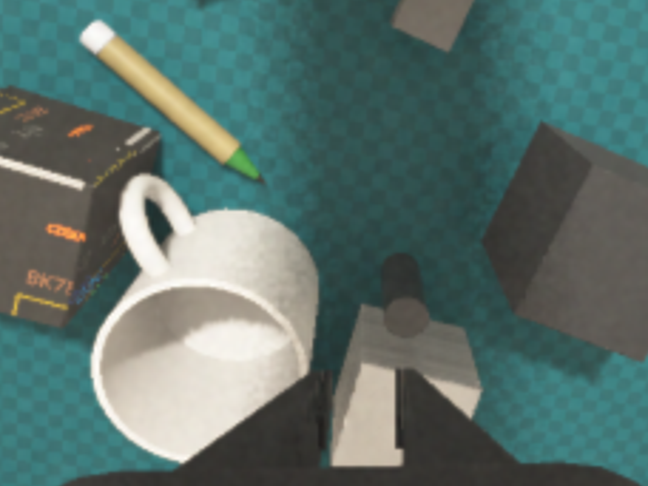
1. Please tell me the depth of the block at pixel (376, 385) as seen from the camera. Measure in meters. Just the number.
0.318
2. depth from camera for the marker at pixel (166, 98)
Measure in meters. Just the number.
0.316
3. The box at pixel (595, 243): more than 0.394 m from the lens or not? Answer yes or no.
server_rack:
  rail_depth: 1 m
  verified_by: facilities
no
